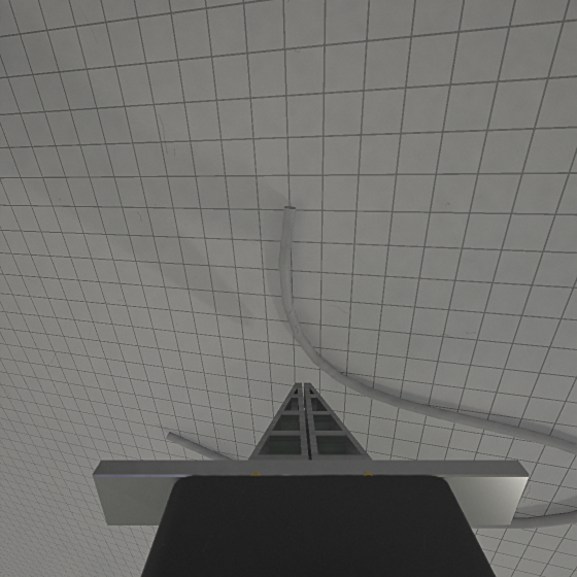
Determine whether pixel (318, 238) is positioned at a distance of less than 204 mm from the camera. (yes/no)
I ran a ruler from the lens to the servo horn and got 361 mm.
Yes
